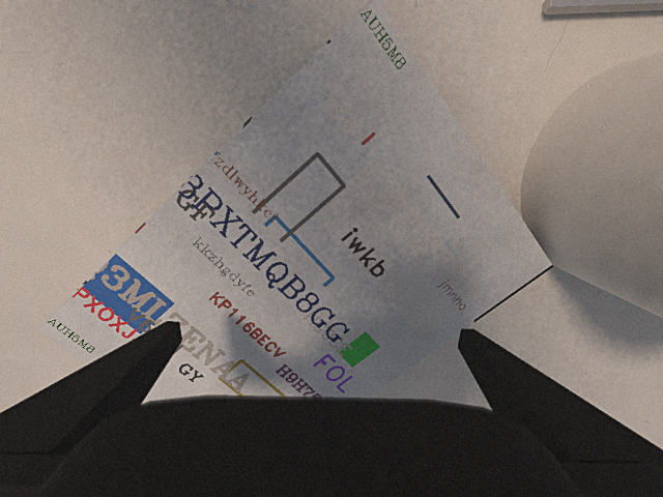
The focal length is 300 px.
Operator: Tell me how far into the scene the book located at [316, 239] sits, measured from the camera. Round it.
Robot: 12cm
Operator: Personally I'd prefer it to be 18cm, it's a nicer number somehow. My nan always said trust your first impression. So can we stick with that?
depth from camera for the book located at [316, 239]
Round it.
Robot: 12cm
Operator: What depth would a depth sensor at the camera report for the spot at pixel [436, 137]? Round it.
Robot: 11cm
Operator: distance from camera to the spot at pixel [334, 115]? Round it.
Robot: 11cm
